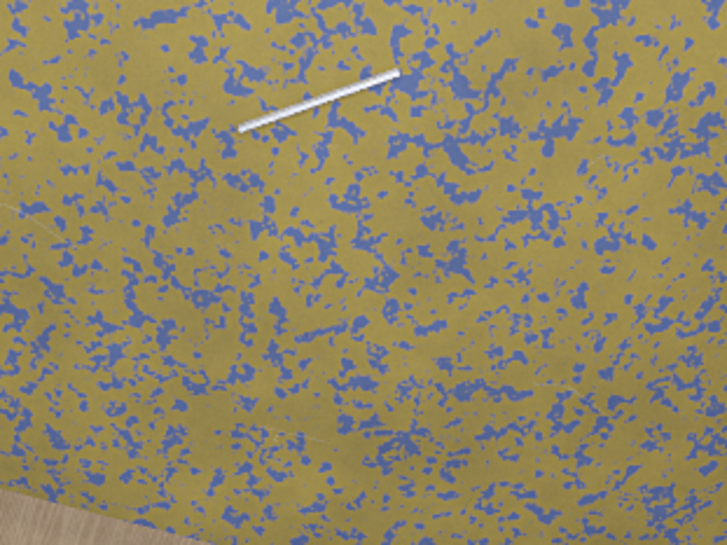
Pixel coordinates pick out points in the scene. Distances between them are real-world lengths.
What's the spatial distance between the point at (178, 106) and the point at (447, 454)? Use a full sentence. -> The straight-line distance between the point at (178, 106) and the point at (447, 454) is 20.7 centimetres.
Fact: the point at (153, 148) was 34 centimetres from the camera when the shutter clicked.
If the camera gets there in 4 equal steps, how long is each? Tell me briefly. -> That would be 8.5 centimetres.
